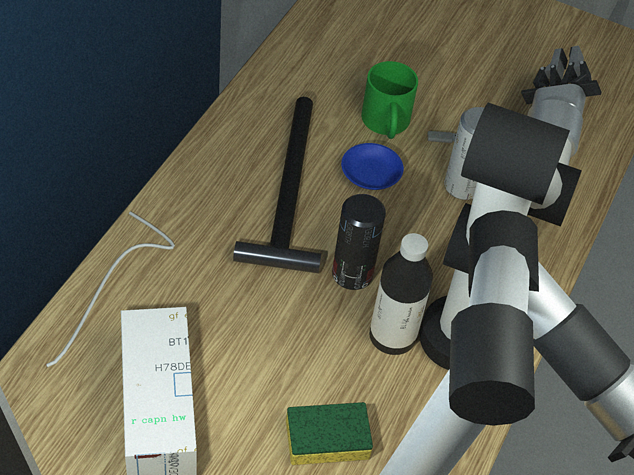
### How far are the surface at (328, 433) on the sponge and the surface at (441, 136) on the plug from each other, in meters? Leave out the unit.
0.524

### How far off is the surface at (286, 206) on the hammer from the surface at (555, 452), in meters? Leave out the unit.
1.102

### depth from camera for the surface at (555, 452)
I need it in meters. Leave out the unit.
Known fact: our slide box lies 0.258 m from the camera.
2.358

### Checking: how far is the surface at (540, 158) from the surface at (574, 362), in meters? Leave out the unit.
0.19

